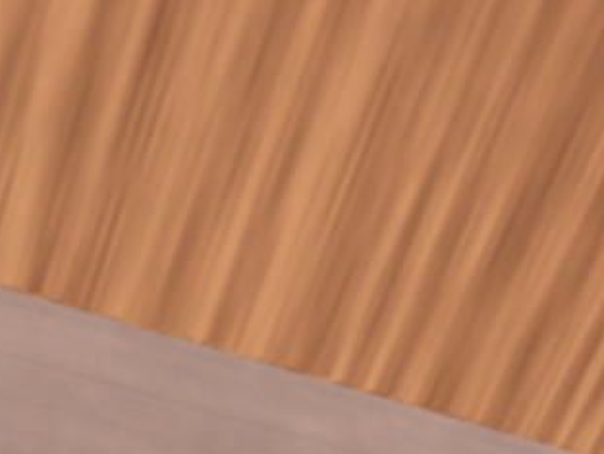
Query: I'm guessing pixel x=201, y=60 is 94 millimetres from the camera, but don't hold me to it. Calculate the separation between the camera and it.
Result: 202 millimetres
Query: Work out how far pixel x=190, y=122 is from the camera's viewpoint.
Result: 206 millimetres
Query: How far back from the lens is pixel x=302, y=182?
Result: 209 millimetres
